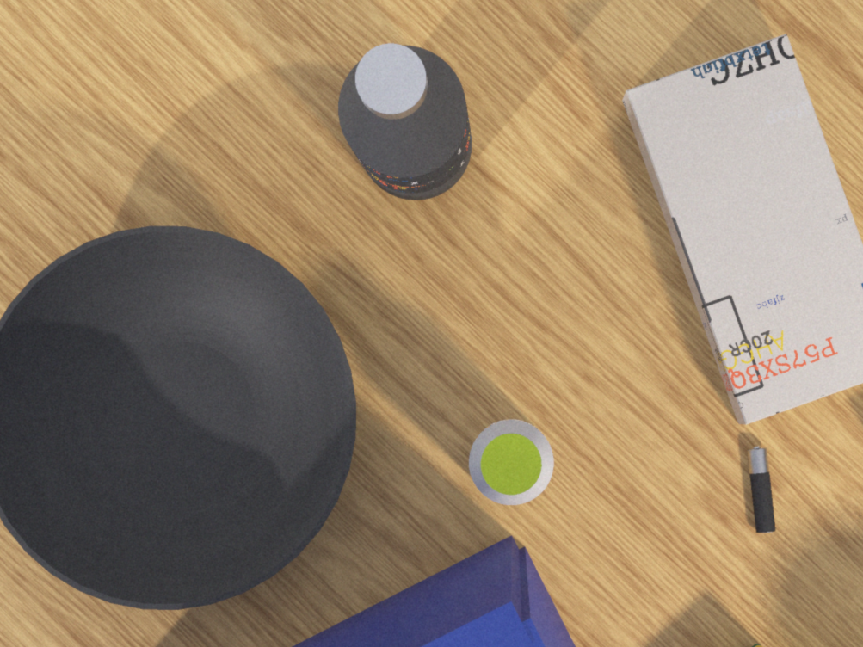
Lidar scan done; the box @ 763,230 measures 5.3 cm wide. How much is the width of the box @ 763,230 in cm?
5.3 cm.
